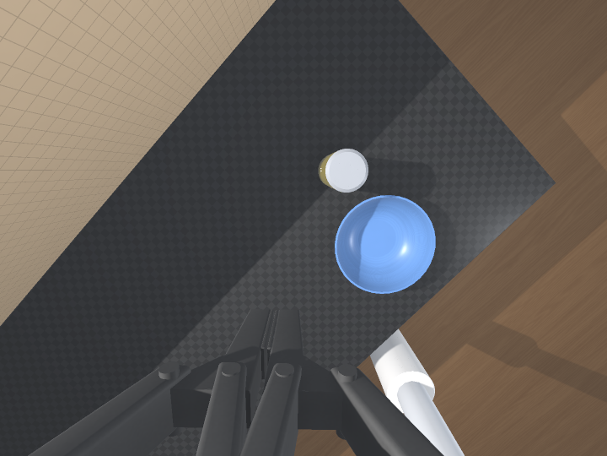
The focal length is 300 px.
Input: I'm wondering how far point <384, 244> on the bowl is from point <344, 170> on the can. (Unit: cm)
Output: The distance is about 20.3 centimetres.
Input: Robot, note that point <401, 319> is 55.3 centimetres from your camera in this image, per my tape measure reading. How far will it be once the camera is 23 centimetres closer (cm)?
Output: That would be 32.3 centimetres.
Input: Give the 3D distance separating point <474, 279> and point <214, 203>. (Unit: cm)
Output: I get 117 centimetres.
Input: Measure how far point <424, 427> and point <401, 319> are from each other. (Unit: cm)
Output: I get 16.5 centimetres.
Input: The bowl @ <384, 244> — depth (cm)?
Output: 52.2 centimetres.
